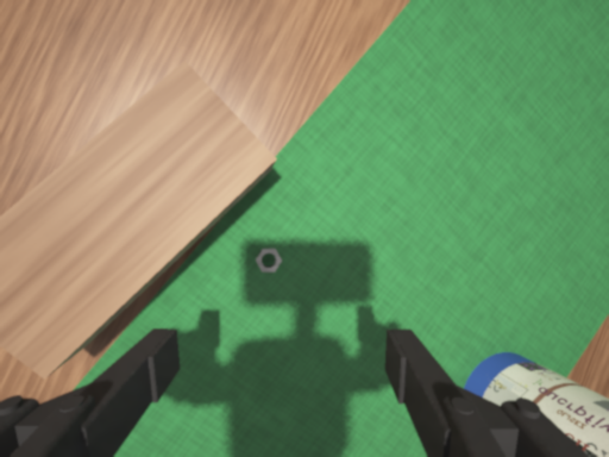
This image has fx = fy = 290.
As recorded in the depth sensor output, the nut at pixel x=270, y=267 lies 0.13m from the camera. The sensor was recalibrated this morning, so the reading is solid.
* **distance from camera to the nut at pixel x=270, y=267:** 0.13m
